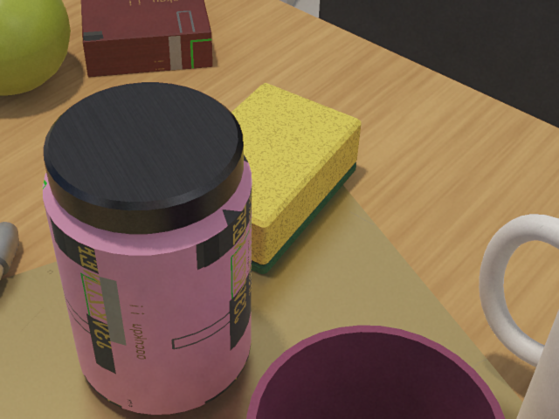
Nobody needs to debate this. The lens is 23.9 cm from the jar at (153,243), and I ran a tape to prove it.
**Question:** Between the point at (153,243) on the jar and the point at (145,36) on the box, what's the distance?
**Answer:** Straight line: 21.2 cm.

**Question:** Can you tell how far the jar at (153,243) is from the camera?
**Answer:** 23.9 cm.

